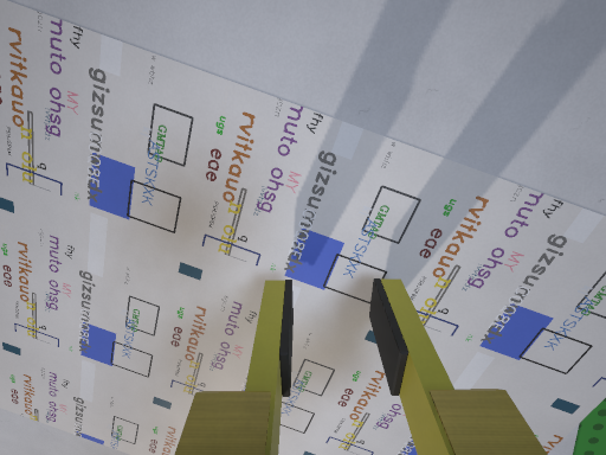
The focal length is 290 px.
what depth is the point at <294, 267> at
11.5 centimetres
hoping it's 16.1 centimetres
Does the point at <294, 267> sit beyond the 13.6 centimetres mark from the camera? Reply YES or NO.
NO
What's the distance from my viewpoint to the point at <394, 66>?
8.8 centimetres
